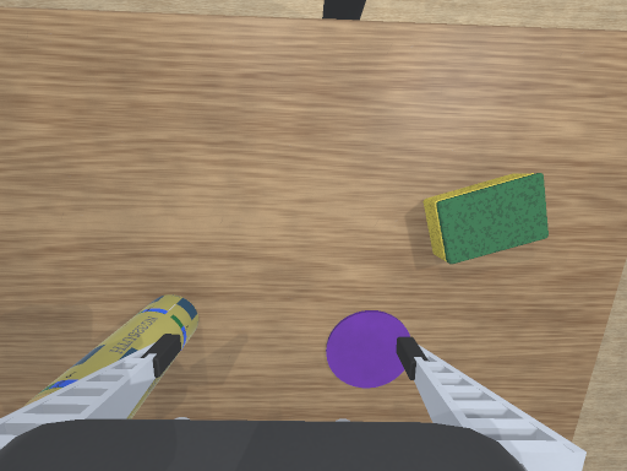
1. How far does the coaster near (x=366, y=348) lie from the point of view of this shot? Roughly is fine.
approximately 11 inches
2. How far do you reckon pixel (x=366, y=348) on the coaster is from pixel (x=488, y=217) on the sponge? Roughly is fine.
approximately 7 inches
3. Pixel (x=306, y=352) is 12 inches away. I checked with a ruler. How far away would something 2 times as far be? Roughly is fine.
24 inches
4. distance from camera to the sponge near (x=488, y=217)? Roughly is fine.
approximately 9 inches
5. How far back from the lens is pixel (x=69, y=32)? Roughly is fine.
approximately 9 inches
